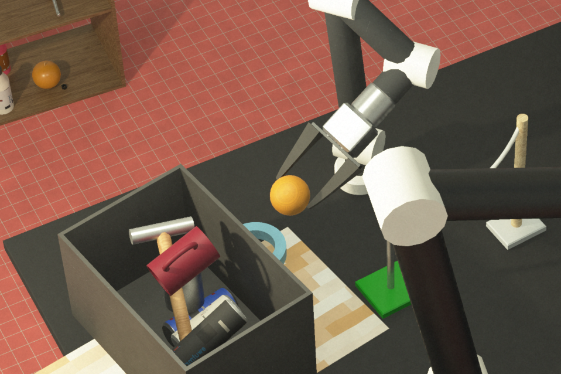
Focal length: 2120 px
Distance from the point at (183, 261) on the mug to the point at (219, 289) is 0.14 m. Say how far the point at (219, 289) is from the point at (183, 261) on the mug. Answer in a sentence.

The straight-line distance between the point at (183, 261) on the mug and the point at (219, 289) is 0.14 m.

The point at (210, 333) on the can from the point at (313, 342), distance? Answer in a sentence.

The straight-line distance between the point at (210, 333) on the can and the point at (313, 342) is 0.14 m.

